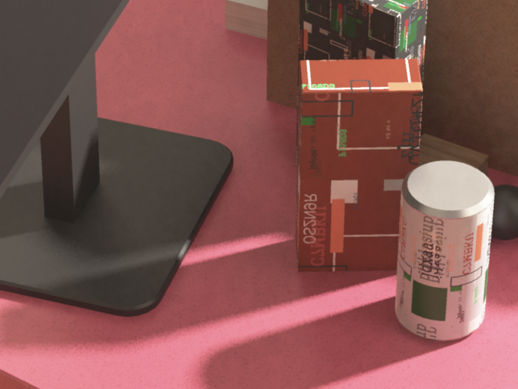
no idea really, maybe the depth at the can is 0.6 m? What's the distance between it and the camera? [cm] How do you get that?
Actual span ≈ 6.5 cm
Endpoints: (398, 248), (488, 253)
Span in the image = √((488 − 398)² + (253 − 248)²) = 90 px
Focal length ≈ 2550 px
Depth = focal length × actual span ÷ span in the image = 2550 × 6.5 ÷ 90 = 184.2 cm
